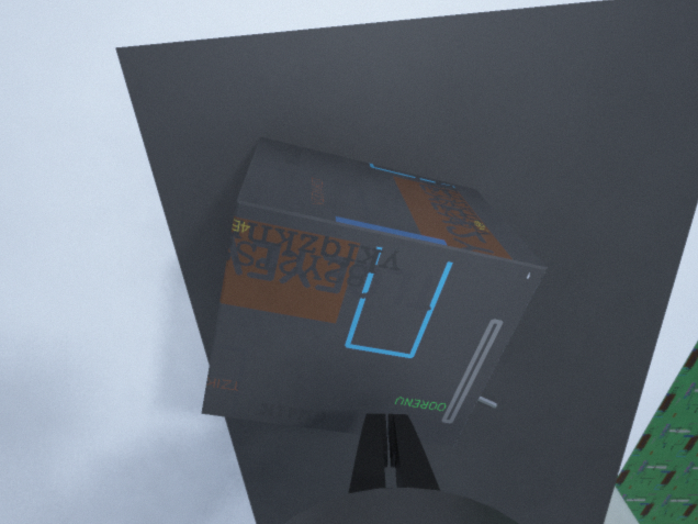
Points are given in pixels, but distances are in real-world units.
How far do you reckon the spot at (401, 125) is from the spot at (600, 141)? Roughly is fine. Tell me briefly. About 10 cm, straight-line.
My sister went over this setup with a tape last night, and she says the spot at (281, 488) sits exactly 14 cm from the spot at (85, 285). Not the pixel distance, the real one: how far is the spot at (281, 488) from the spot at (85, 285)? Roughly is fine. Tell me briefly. According to the information above, 14 cm.
